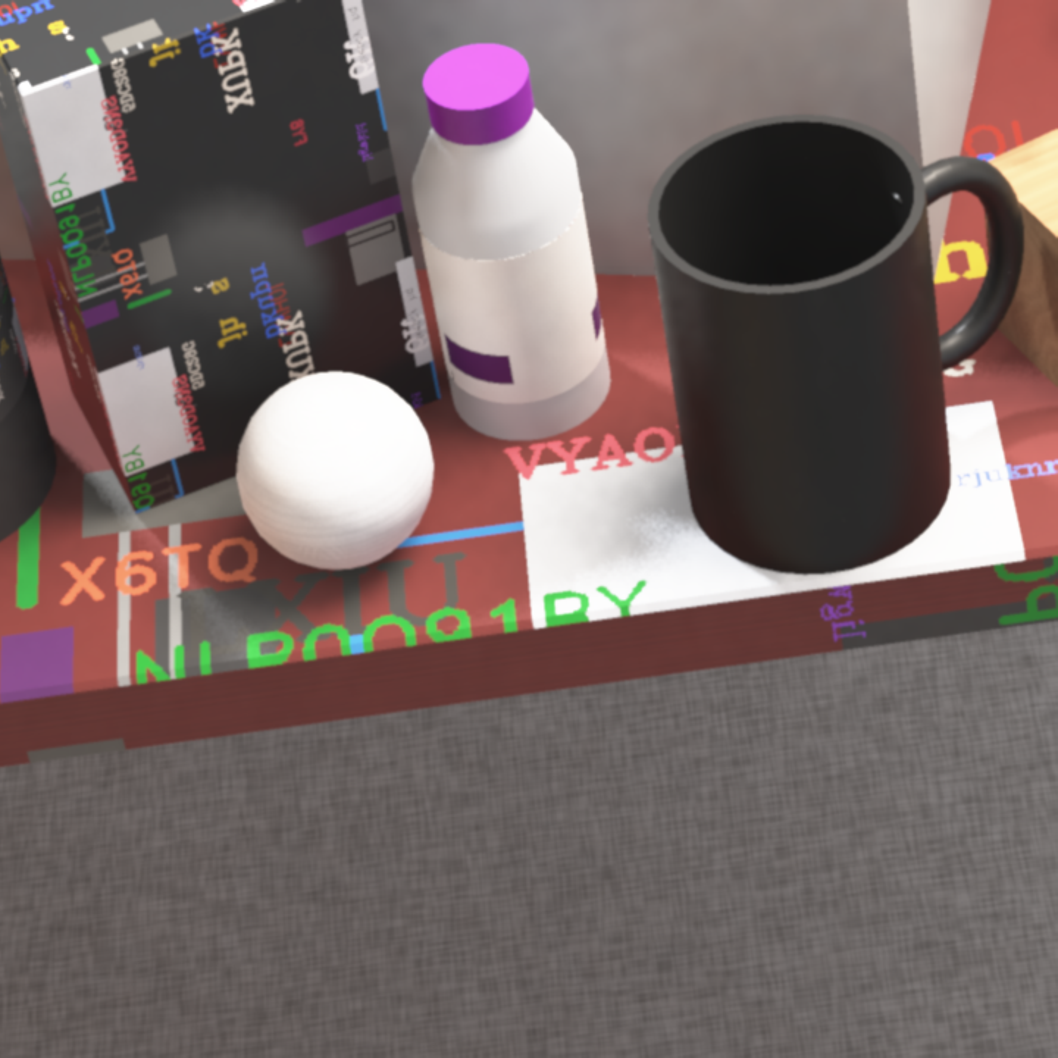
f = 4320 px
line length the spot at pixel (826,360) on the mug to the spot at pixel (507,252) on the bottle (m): 0.112
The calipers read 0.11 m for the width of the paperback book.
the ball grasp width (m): 0.055
